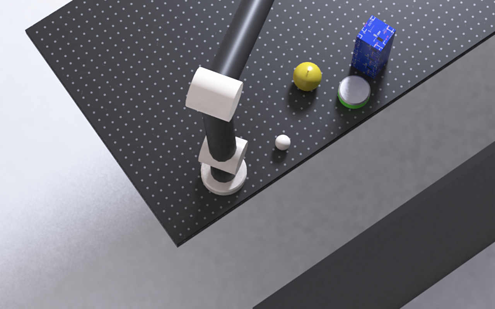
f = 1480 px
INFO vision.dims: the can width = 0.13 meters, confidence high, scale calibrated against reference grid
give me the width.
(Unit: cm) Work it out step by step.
True size ≈ 13.0 cm (as stated)
So the width is 13.0 cm.
